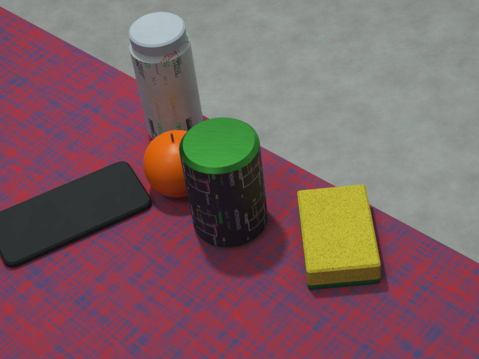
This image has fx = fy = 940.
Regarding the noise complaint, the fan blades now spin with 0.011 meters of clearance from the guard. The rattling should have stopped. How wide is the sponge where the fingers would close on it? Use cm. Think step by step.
Distance ≈ 87.1 cm
Endpoints: (302, 241), (374, 232)
Size in the image = √((374 - 302)² + (241 - 232)²) = 73 px
Physical size = distance · size in the image / focal length = 87.1 · 73 / 940 = 6.8 cm
